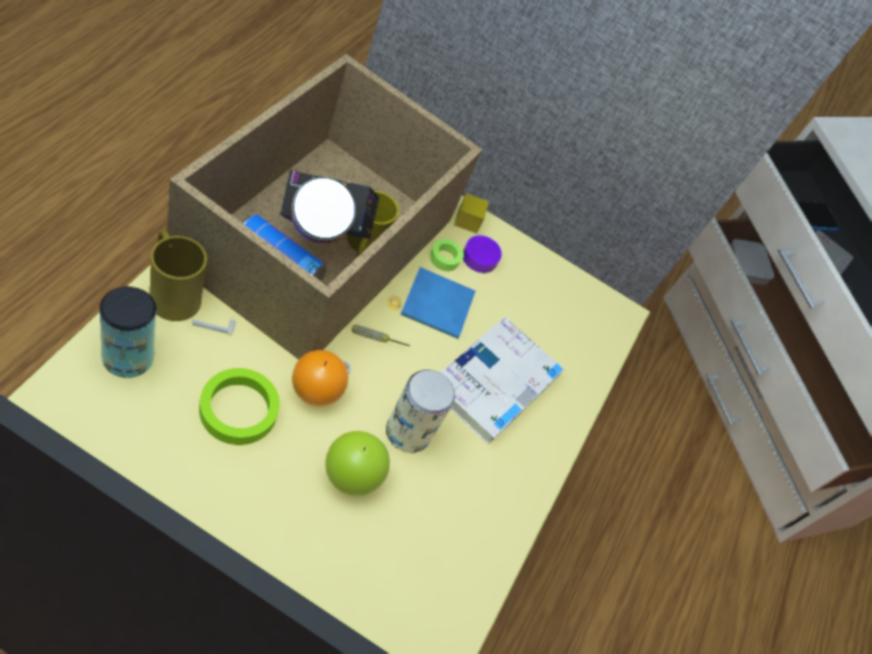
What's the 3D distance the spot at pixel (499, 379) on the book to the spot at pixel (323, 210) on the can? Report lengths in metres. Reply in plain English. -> It's about 0.35m.
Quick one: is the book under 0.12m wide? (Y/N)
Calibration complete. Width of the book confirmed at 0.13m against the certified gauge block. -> N
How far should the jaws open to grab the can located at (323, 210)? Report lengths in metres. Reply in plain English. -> 0.09m wide.
